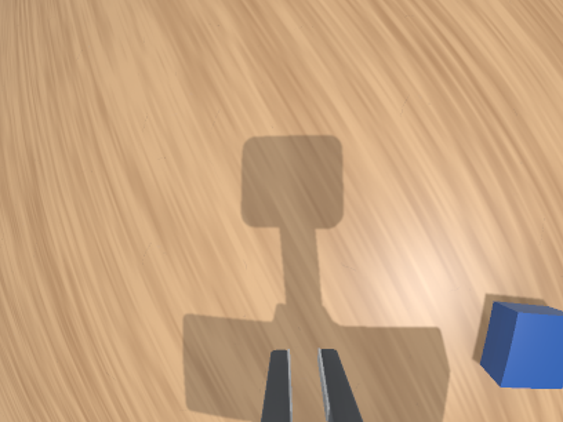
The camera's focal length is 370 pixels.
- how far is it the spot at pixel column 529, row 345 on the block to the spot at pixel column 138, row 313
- 19.1 cm
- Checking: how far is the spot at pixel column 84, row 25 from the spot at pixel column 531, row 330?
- 32.3 cm
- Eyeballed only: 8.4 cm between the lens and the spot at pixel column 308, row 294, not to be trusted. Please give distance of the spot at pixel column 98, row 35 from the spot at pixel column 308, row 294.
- 22 cm
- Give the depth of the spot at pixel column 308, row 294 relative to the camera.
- 16.9 cm
